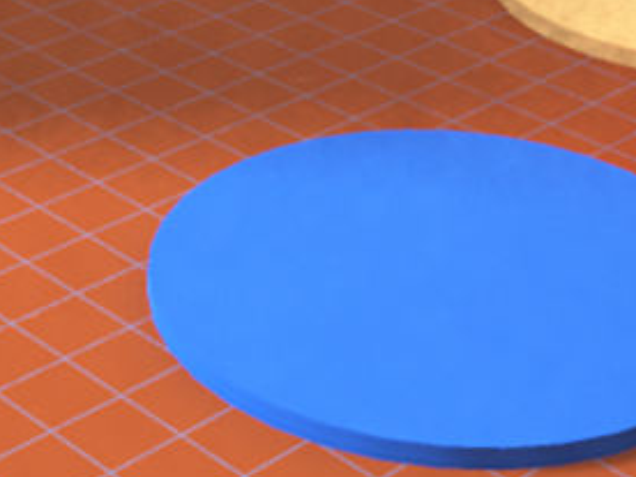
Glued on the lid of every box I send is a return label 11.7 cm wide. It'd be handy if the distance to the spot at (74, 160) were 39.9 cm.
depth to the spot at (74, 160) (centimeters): 34.2
